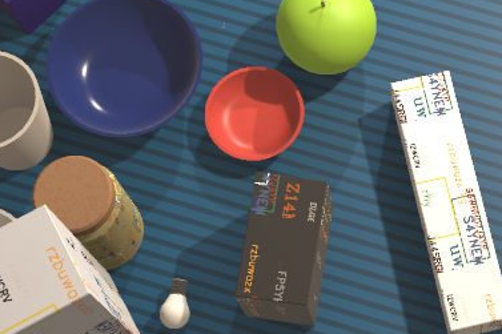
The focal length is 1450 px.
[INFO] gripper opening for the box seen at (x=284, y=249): 6 centimetres
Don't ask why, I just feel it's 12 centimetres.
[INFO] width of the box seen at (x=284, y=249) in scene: 6 centimetres
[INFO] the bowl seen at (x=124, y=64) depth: 116 centimetres
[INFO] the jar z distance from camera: 101 centimetres
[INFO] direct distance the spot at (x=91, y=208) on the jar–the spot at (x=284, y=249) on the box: 14 centimetres
